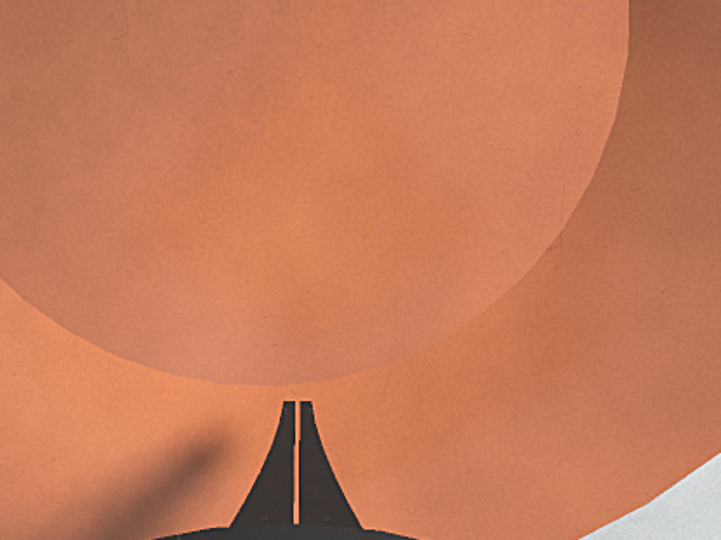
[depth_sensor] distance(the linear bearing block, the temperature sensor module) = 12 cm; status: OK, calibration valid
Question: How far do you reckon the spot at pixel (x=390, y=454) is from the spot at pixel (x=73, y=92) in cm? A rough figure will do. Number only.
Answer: 10

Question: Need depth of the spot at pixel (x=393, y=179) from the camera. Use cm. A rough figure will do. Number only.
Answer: 14

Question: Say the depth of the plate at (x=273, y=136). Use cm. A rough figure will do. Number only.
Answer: 13

